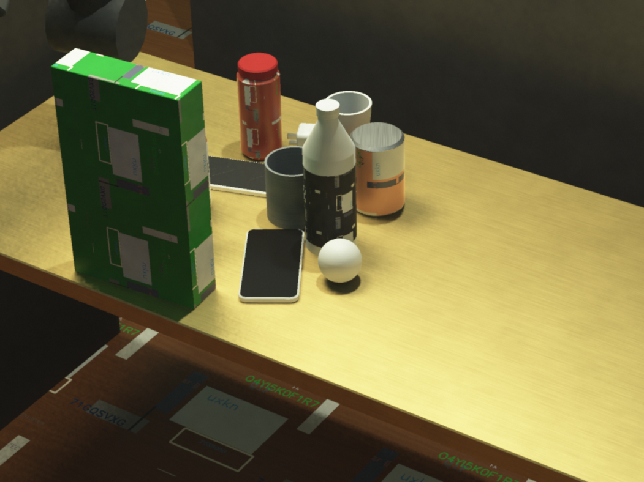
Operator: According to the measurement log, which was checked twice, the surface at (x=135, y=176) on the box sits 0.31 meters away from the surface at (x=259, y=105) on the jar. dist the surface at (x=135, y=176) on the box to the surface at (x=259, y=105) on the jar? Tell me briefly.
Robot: That's given as 0.31 meters.
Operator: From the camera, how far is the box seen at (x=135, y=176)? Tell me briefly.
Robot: It's 2.05 meters away.
